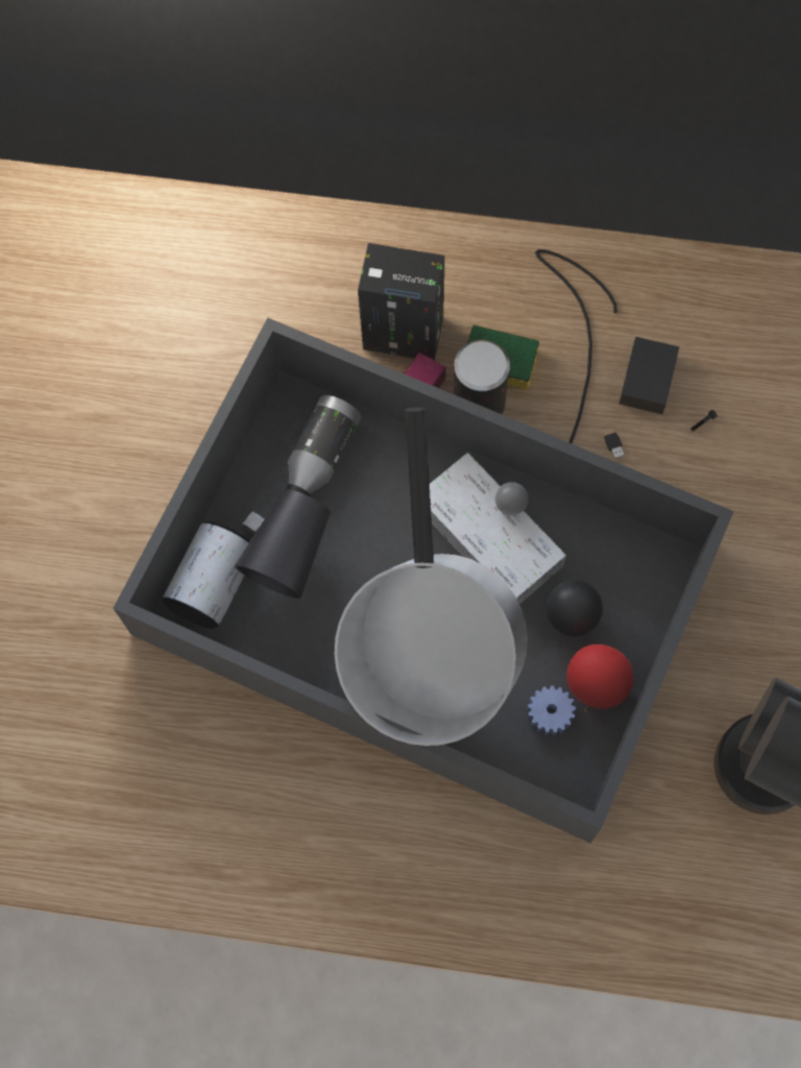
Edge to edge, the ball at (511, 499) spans 0.04 metres.
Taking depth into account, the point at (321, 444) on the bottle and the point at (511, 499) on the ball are 0.24 metres apart.
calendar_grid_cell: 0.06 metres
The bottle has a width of 0.05 metres.
